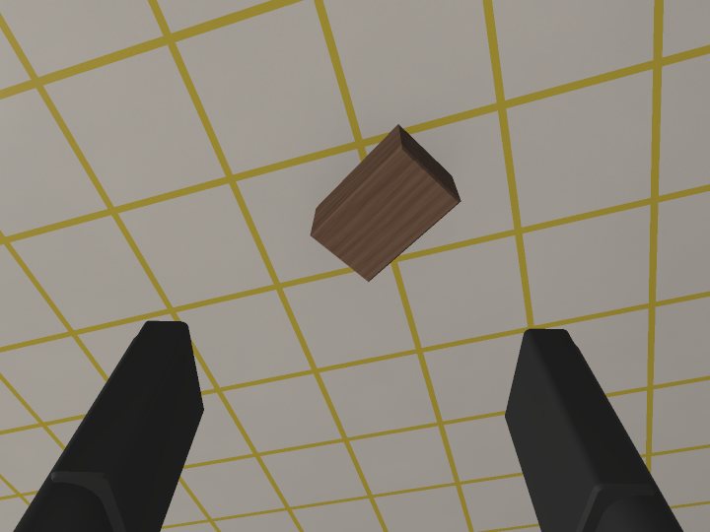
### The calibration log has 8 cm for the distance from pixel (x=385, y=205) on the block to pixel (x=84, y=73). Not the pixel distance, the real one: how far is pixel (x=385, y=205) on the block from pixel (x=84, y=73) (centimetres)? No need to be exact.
8

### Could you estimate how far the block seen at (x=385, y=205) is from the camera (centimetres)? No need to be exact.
12

